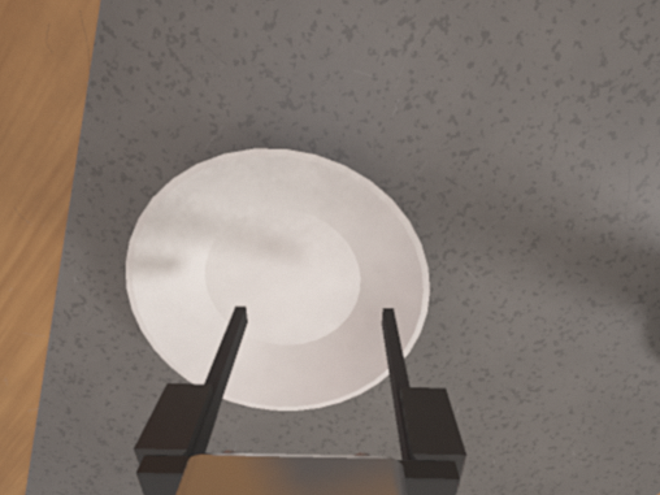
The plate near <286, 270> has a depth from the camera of 8 inches.
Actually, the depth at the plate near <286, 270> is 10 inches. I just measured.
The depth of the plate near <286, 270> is 10 inches.
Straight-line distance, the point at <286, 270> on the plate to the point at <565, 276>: 7 inches.
